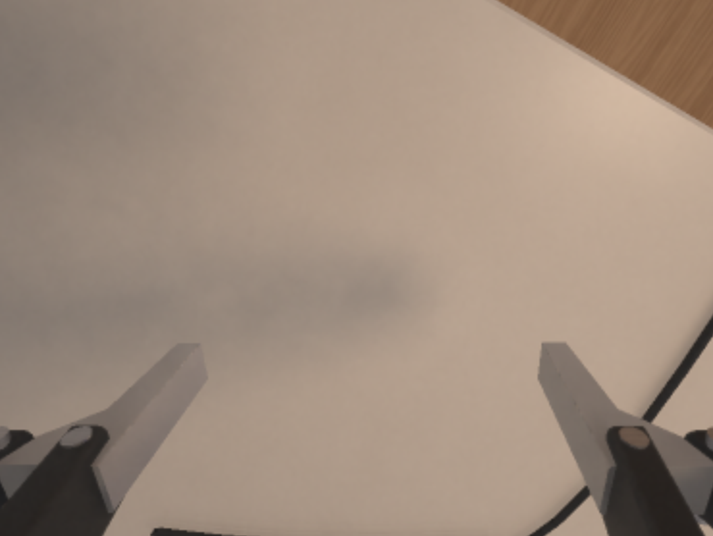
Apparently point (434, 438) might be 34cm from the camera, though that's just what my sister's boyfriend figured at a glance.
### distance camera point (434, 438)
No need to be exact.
That's 19cm.

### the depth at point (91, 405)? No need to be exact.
It's roughly 20cm from the lens.

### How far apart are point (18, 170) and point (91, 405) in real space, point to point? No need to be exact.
Approximately 10cm.

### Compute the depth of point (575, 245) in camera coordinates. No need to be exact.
It's roughly 15cm from the lens.

